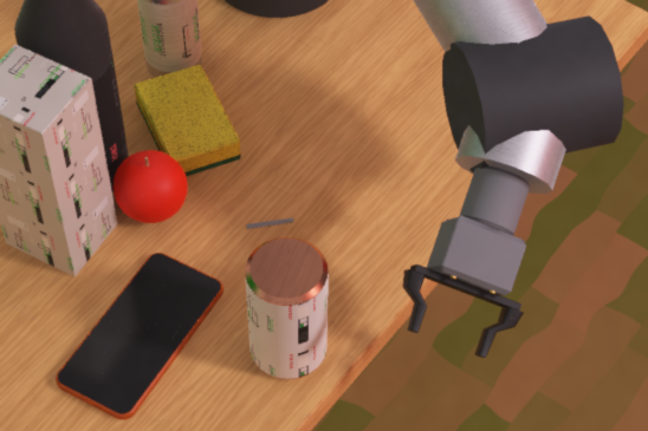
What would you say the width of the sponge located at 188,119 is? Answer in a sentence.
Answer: My estimate is 7.1cm.
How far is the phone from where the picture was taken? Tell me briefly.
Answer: Estimated at 127.5cm.
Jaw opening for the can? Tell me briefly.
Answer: Just about 6.4cm.
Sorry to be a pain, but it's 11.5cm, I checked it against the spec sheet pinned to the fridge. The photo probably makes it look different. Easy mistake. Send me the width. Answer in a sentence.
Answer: The answer is 11.5cm.
